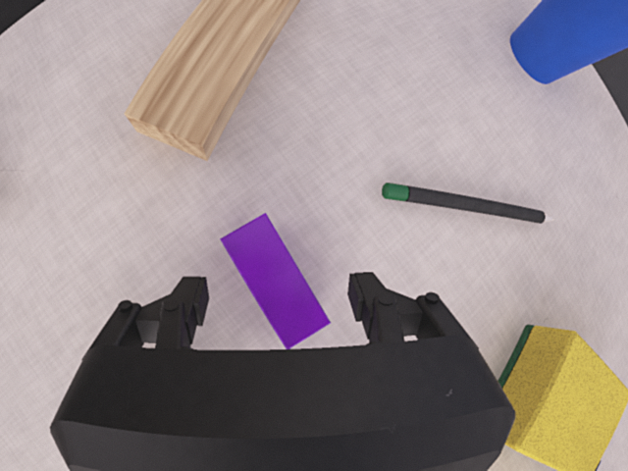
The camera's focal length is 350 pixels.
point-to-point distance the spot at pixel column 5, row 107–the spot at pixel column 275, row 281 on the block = 6.9 inches
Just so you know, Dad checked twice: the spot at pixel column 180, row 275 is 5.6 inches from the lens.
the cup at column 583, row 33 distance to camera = 5.4 inches
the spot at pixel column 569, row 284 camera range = 7.3 inches
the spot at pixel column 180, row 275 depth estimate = 5.6 inches
